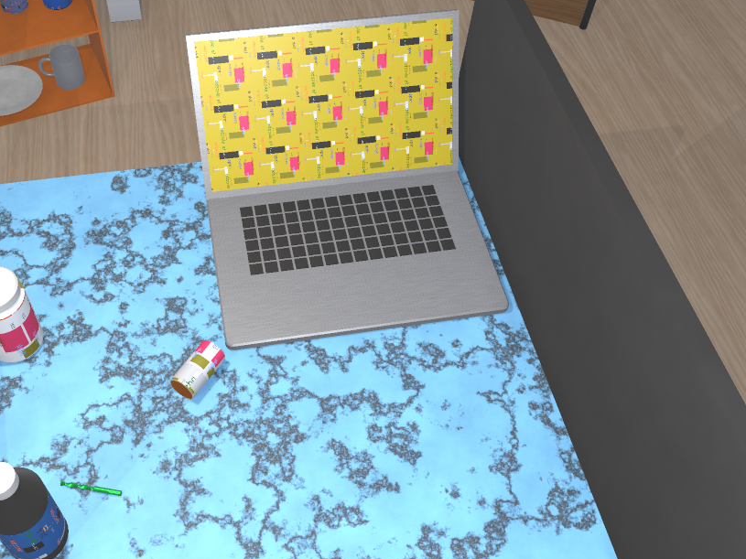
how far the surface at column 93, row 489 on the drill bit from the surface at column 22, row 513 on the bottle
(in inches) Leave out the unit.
5.1

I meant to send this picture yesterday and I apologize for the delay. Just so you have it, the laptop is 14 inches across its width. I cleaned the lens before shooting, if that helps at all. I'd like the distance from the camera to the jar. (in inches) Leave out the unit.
35.3

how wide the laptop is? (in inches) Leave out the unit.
14

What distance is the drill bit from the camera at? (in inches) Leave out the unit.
34.5

